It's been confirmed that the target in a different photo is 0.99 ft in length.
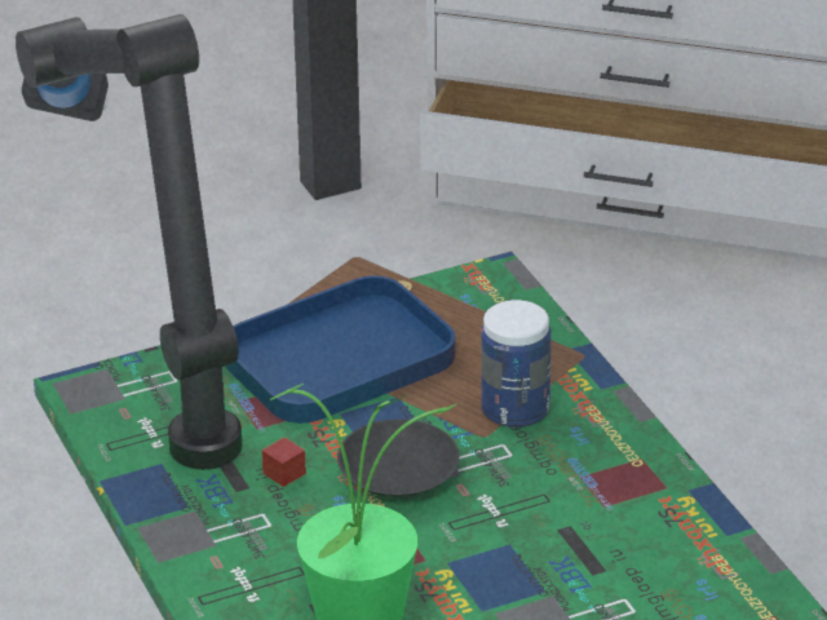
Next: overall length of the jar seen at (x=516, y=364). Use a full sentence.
The span of the jar seen at (x=516, y=364) along its longest direction is 0.5 ft.
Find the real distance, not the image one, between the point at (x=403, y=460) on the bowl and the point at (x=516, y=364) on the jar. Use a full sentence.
Between the point at (x=403, y=460) on the bowl and the point at (x=516, y=364) on the jar, the distance is 0.6 ft.
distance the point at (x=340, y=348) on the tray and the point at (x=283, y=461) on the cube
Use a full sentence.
The segment joining the point at (x=340, y=348) on the tray and the point at (x=283, y=461) on the cube has a length of 0.9 ft.
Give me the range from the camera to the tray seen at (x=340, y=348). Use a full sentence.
The distance from the camera to the tray seen at (x=340, y=348) is 11.7 ft.
